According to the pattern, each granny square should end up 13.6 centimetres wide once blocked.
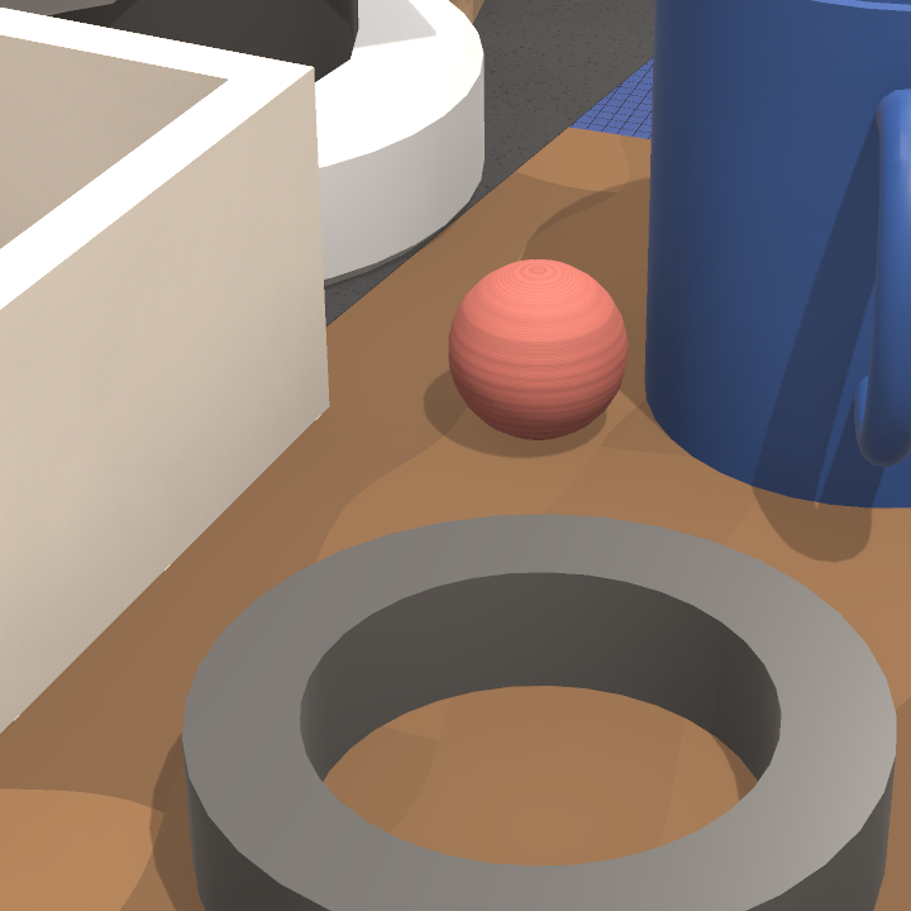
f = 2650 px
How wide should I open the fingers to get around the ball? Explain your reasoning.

Depth ~ 52.0 cm
Opposite edges: (475, 286), (602, 413)
Span in pixels = sqrt((602 - 475)**2 + (413 - 286)**2) = 180 px
Physical span = depth * span in pixels / focal length = 52.0 * 180 / 2650 = 3.5 cm
